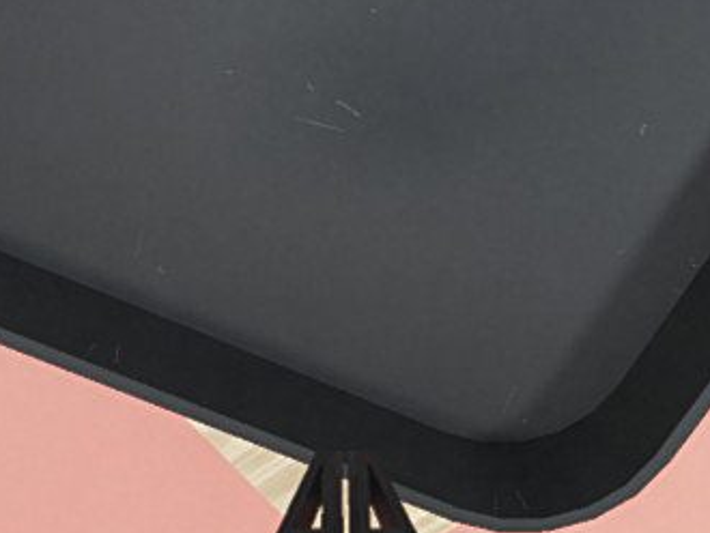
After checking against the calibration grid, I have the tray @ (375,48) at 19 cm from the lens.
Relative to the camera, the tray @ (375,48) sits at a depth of 19 cm.
